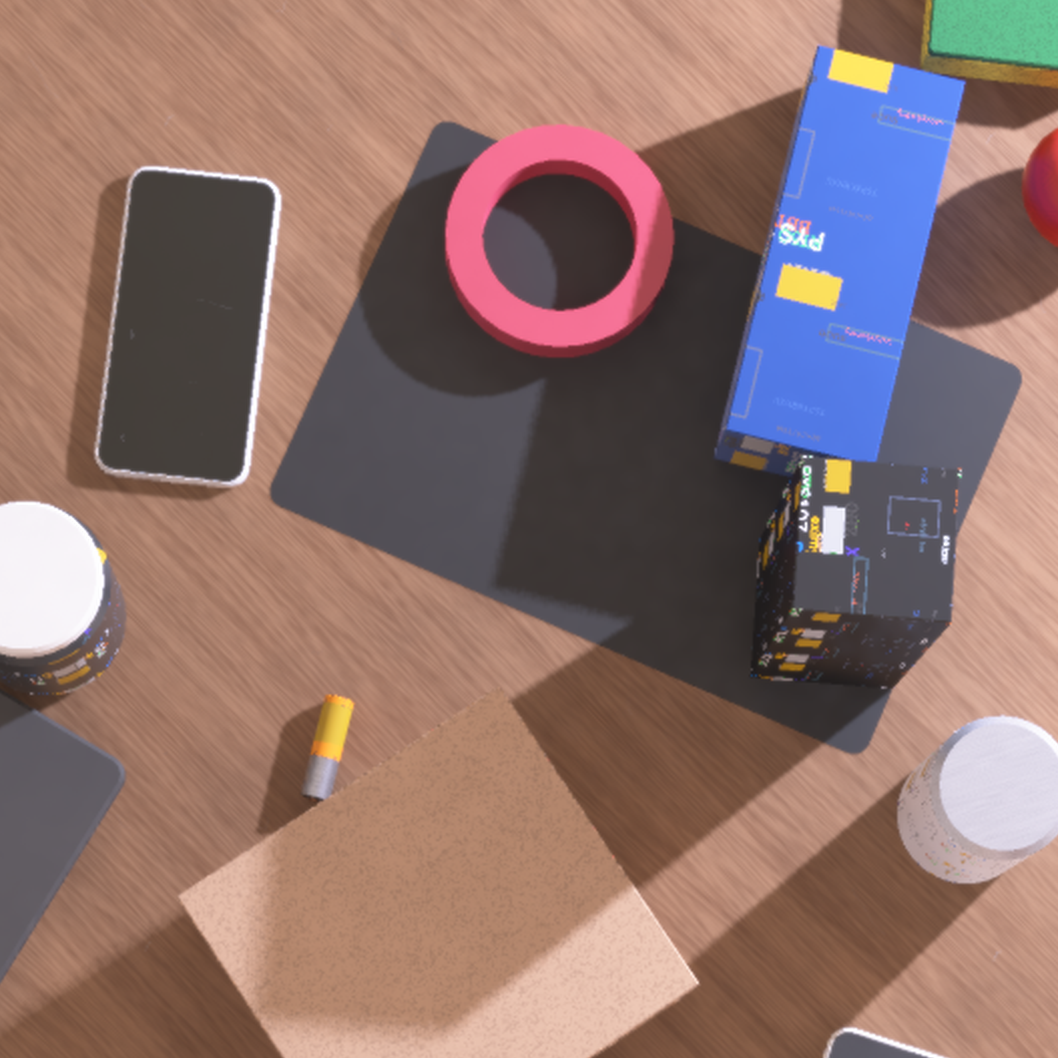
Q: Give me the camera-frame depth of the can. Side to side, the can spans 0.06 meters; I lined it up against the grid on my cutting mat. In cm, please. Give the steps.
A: Real size = 6.0 cm (your figure)
Opposite edges: (938, 749), (1033, 853)
Size in the image = sqrt((1033 - 938)**2 + (853 - 749)**2) = 141 px
Focal length ~ 3750 px
Depth = focal length * real size / size in the image = 3750 * 6.0 / 141 = 159.6 cm
